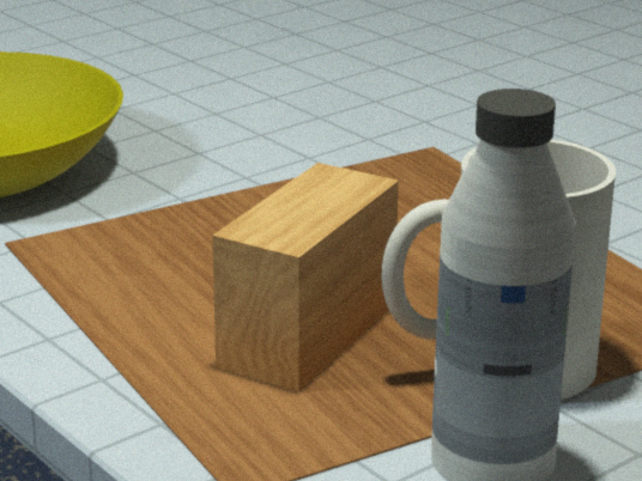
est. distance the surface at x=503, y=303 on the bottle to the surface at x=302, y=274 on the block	11.6 centimetres.
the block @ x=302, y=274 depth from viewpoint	69.5 centimetres.
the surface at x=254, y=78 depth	110.4 centimetres.
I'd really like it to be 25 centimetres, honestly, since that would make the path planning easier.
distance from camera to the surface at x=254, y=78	110.4 centimetres.
